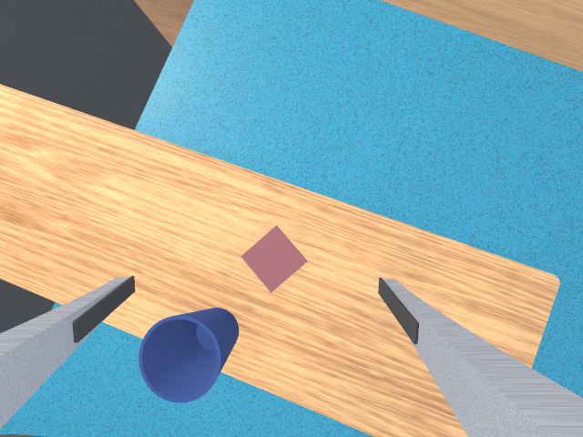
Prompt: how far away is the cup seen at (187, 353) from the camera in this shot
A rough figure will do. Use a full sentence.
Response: Along the camera's viewing axis, the cup seen at (187, 353) is 0.38 m out.

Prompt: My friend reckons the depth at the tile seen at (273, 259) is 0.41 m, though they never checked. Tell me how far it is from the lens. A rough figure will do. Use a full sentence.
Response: Along the camera's viewing axis, the tile seen at (273, 259) is 0.4 m out.

